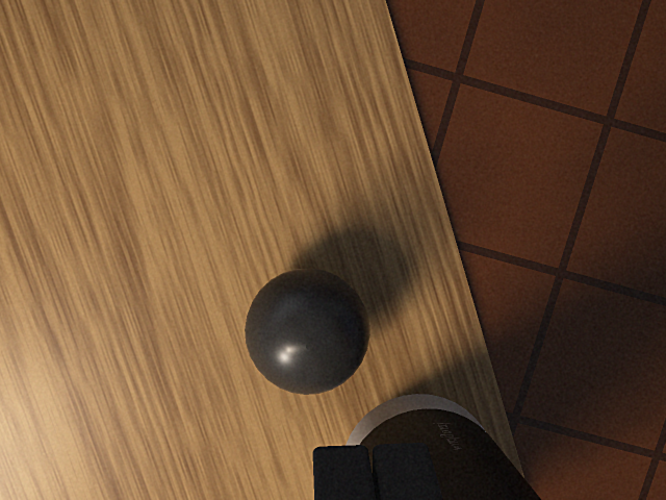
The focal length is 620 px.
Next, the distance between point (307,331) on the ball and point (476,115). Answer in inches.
About 3.9 inches
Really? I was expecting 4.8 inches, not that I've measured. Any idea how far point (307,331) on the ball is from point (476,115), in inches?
About 3.9 inches
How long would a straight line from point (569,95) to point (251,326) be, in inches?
About 5.3 inches
